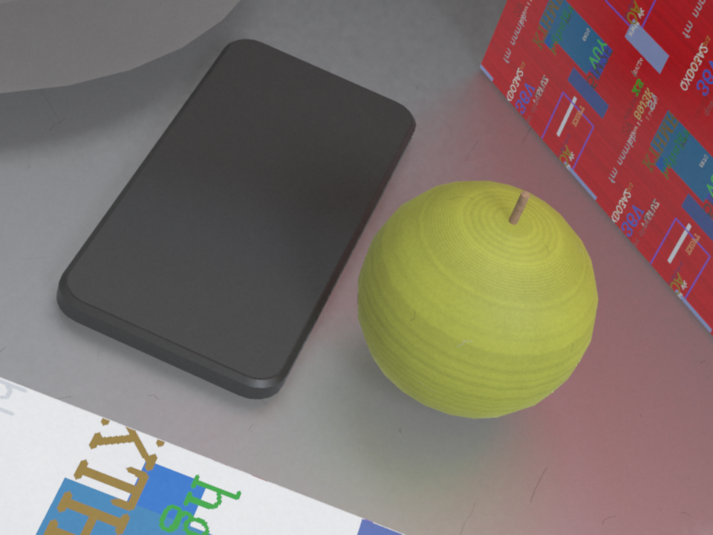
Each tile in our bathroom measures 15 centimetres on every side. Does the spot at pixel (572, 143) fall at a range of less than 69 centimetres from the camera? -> yep
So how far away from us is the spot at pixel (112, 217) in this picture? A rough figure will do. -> approximately 49 centimetres
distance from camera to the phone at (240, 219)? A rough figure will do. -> approximately 51 centimetres
